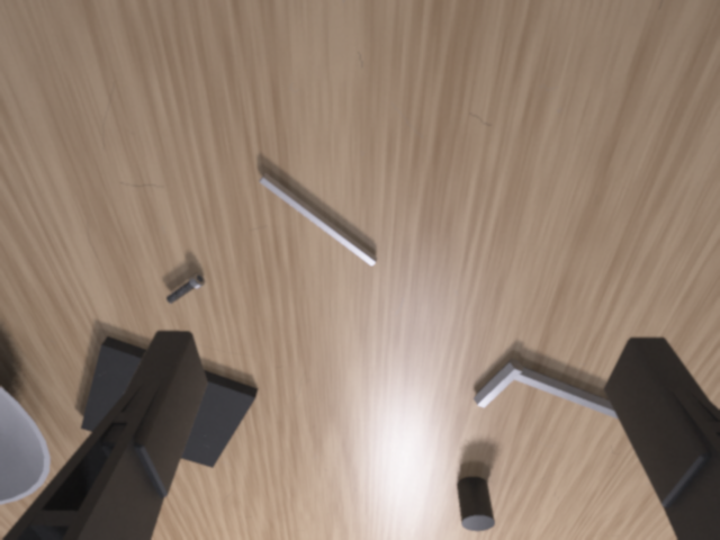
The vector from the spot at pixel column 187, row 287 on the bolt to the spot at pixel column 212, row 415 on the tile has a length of 8.7 cm.
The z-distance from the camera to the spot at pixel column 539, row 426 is 24.7 cm.
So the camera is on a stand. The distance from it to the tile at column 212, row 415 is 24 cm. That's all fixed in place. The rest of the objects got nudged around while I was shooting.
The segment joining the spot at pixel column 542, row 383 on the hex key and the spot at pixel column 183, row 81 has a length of 19.2 cm.
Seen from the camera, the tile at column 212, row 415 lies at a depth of 24 cm.
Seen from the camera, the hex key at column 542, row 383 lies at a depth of 21.3 cm.
